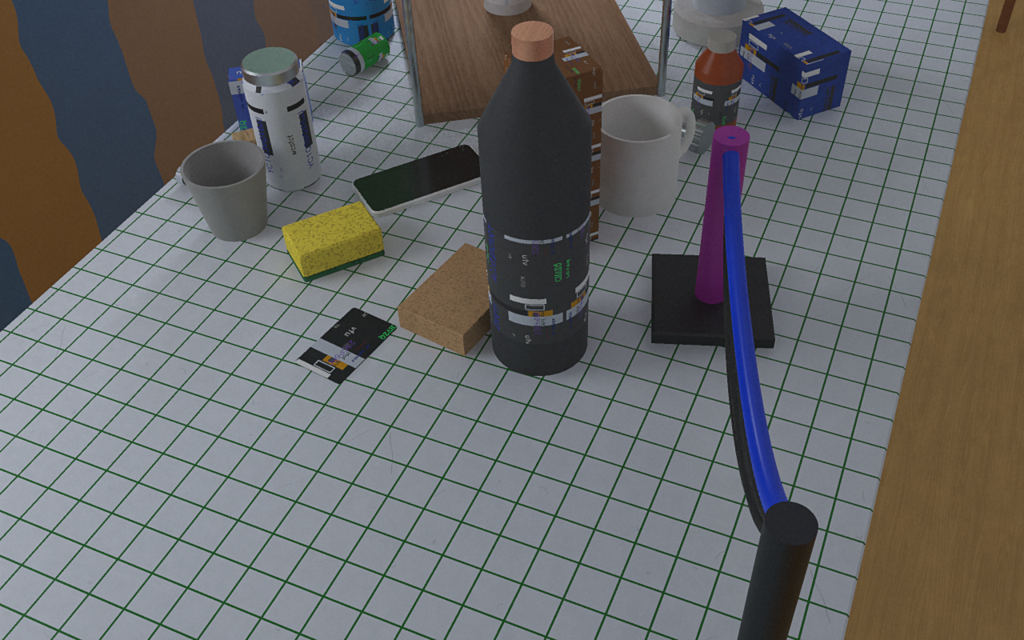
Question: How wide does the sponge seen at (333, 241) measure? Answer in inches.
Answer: 2.4 in, roughly.

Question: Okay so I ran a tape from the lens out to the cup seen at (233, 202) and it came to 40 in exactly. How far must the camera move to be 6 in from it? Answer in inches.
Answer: It works out to 34 in.

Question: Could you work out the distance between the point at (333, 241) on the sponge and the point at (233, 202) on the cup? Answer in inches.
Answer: I get 4.3 in.

